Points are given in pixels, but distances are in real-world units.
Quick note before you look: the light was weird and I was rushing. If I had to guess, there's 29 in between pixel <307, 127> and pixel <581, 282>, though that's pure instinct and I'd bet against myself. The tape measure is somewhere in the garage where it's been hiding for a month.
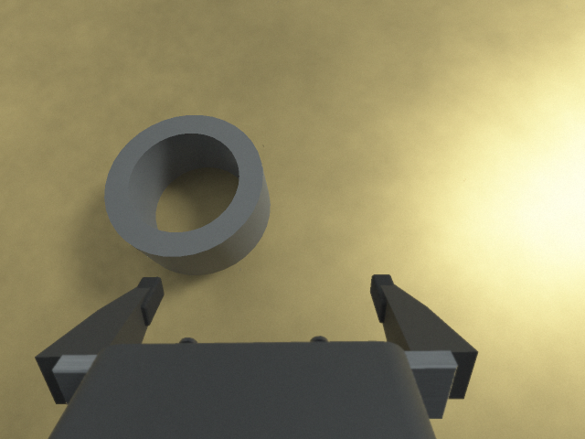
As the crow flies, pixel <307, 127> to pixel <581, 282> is 9.2 in.
